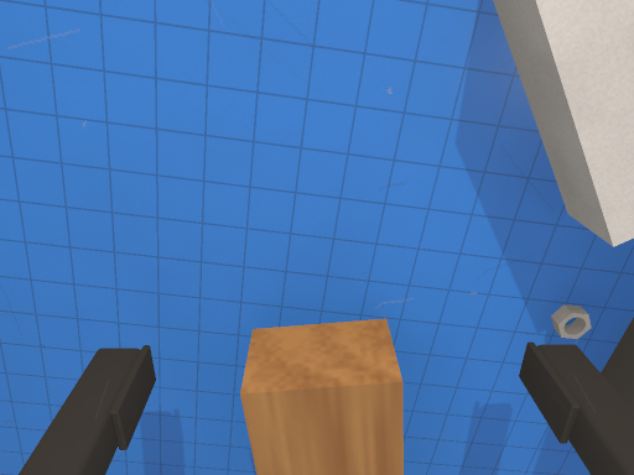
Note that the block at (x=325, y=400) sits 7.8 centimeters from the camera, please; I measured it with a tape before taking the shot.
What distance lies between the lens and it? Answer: 7.8 centimeters
